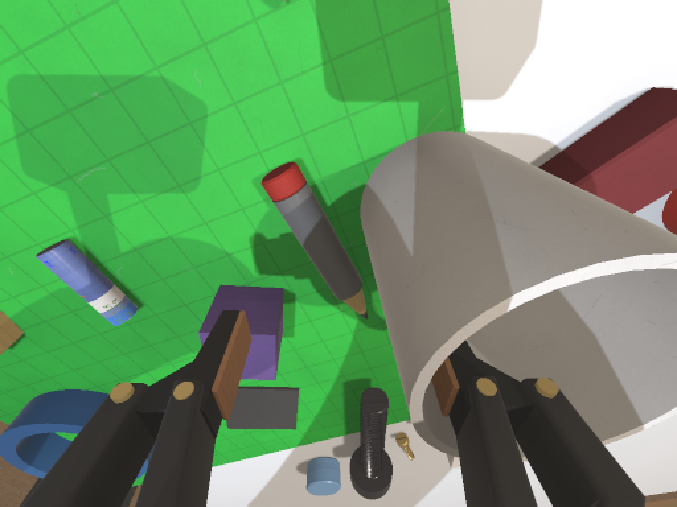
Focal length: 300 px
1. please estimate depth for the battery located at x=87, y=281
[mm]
149 mm
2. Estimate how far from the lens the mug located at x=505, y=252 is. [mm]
57 mm
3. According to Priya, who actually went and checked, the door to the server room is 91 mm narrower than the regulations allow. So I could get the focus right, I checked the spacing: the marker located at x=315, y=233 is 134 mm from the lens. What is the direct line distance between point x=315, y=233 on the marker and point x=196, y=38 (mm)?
84 mm
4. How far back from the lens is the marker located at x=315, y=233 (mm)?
134 mm
